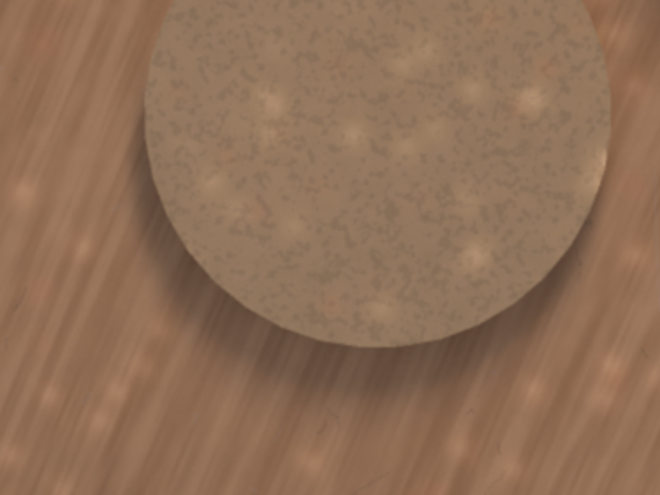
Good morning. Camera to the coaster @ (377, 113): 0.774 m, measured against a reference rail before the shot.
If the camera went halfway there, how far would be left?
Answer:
0.387 m
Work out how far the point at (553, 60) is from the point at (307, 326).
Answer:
0.075 m
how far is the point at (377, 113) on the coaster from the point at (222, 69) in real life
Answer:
0.033 m
